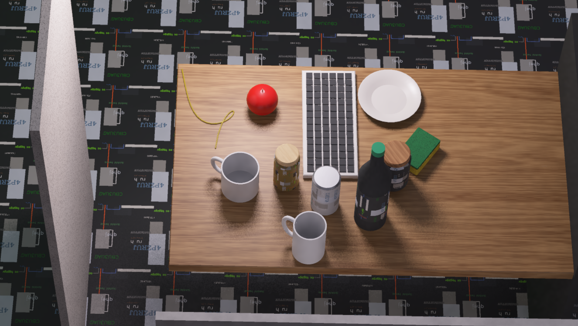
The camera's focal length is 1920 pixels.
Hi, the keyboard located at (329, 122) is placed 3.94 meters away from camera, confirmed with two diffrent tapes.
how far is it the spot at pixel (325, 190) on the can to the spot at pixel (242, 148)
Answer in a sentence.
A string stretched from the spot at pixel (325, 190) on the can to the spot at pixel (242, 148) would measure 0.25 meters.
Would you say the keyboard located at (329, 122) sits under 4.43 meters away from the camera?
yes
